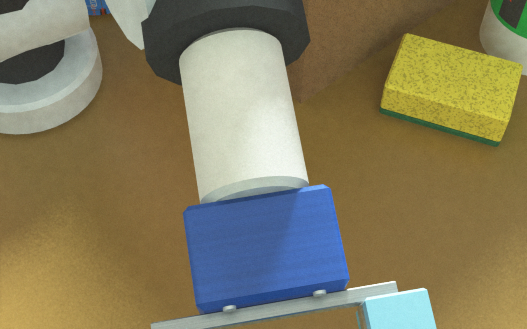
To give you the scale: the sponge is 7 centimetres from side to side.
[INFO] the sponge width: 7 centimetres.
